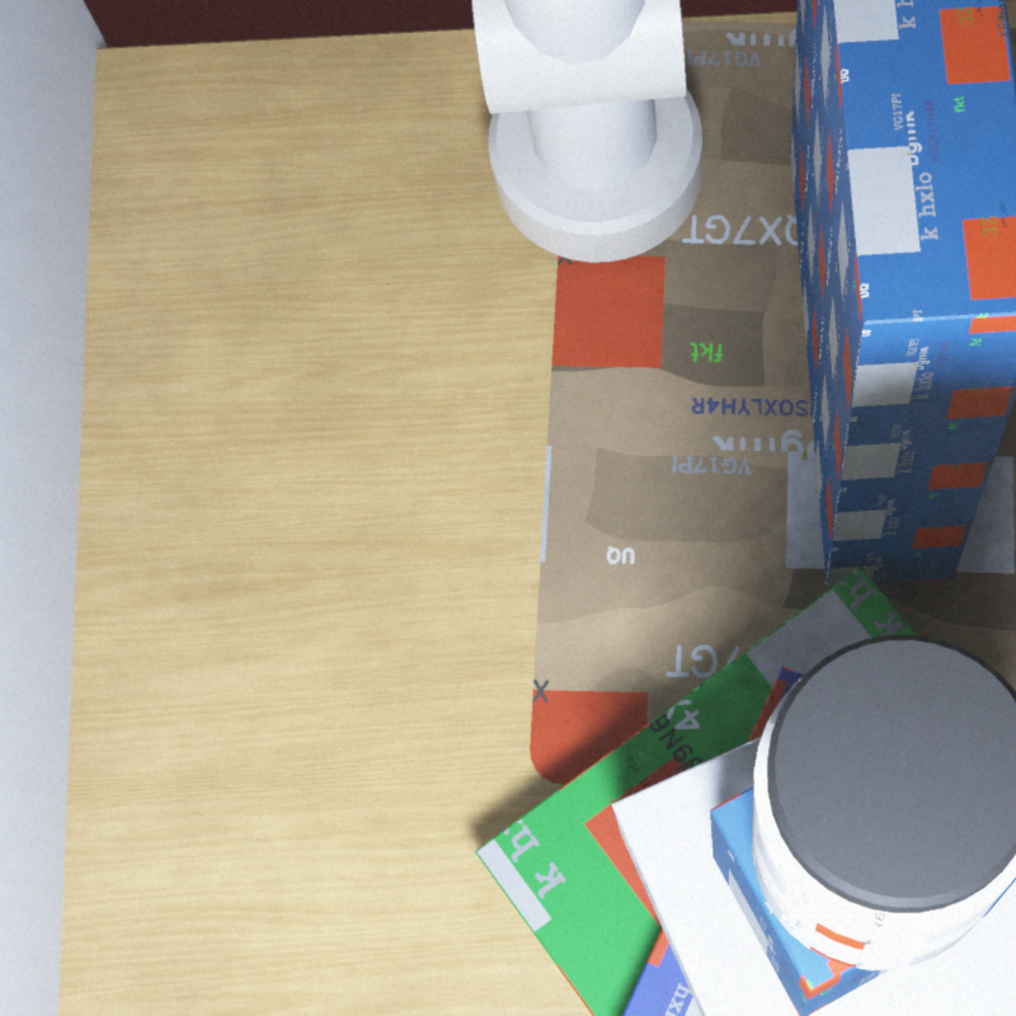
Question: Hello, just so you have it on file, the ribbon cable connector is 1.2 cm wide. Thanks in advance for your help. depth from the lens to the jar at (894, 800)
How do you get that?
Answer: Actual span ≈ 7.3 cm
Edges: (777, 706), (1001, 891)
Apparent span = sqrt((1001 - 777)^2 + (891 - 706)^2) = 291 px
Focal length ≈ 2120 px
Depth = focal length * actual span / apparent span = 2120 * 7.3 / 291 = 53.2 cm
